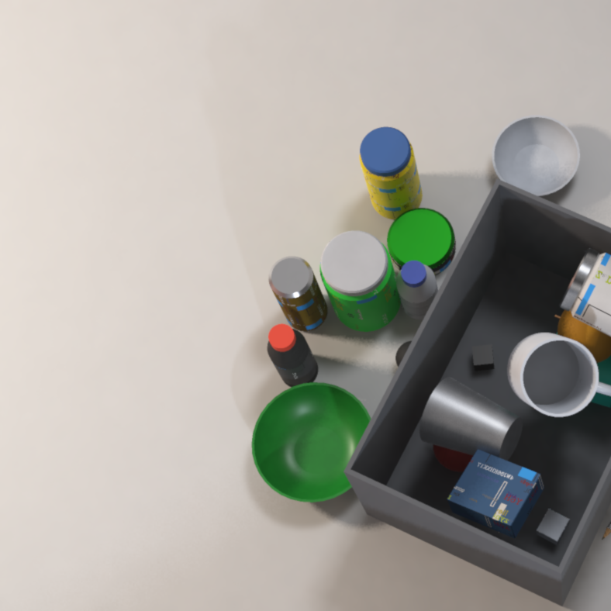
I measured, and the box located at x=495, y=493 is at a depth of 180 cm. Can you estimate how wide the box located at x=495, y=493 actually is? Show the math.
Distance = 180.0 cm (from the question)
Edges: (460, 478), (532, 508)
Apparent span = sqrt((532 - 460)**2 + (508 - 478)**2) = 78 px
Focal length ~ 1680 px
Actual span = distance * apparent span / focal length = 180.0 * 78 / 1680 = 8.4 cm
